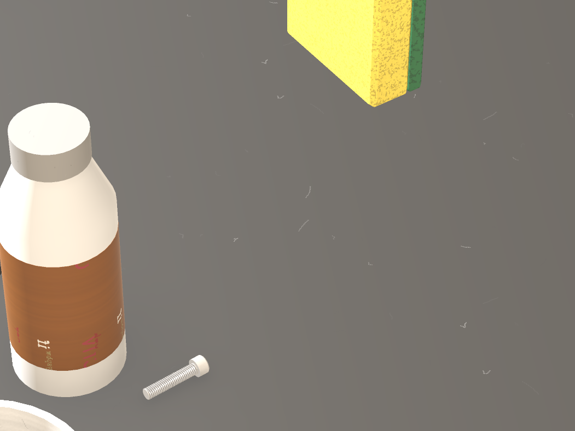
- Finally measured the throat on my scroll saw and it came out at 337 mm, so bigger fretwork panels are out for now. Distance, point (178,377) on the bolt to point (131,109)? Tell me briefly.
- Around 176 mm, point to point.
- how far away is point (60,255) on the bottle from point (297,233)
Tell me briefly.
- roughly 151 mm
